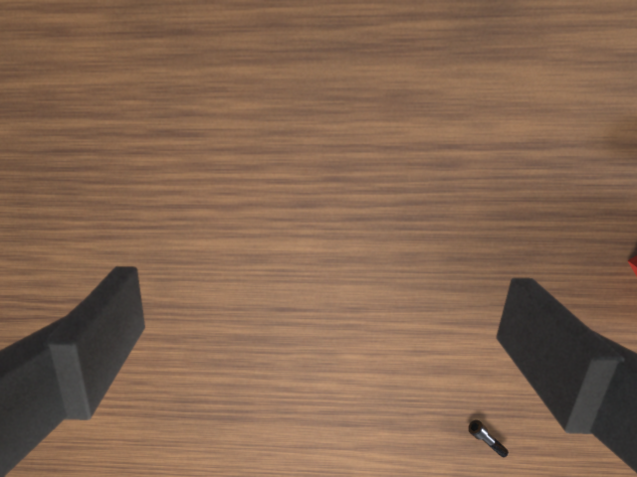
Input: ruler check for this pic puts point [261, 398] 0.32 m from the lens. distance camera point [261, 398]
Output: No need to estimate: it's 0.32 m.
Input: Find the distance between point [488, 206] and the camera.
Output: 0.252 m.
